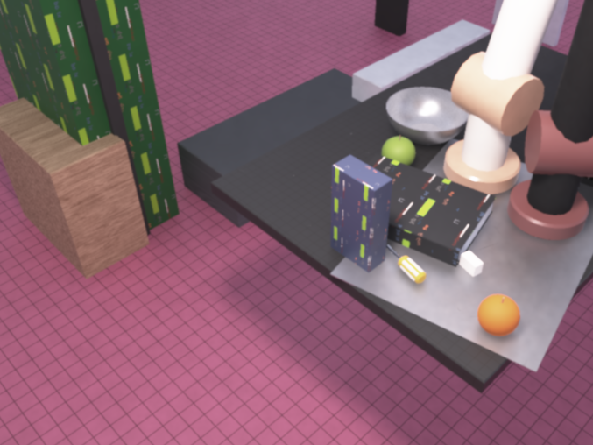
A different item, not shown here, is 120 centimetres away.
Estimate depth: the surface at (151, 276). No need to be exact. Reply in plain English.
Depth: 211 centimetres.
